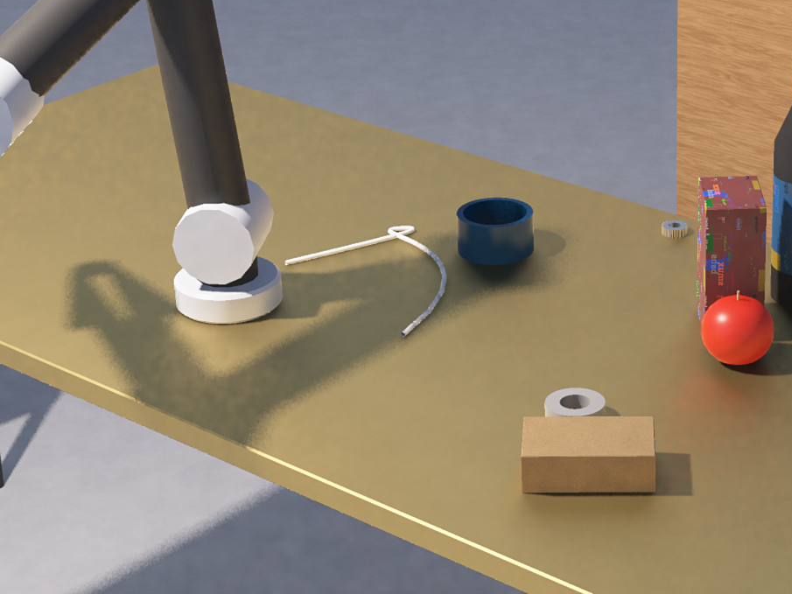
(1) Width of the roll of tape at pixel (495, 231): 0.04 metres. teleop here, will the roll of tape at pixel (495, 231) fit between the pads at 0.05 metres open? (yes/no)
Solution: Yes
